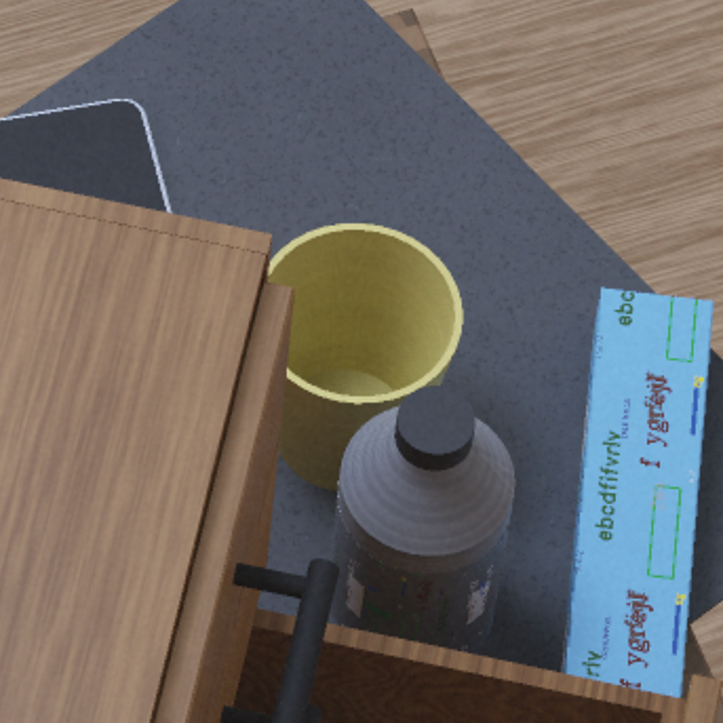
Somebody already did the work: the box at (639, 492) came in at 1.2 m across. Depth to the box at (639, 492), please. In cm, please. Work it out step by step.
1.2 m can't be right, so I'll go by the picture.
True span ≈ 4.6 cm
Edges: (580, 487), (696, 498)
Span in the image = √((696 − 580)² + (498 − 487)²) = 117 px
Focal length ≈ 6230 px
Distance from the camera = focal length × true span / span in the image = 6230 × 4.6 / 117 = 244.9 cm
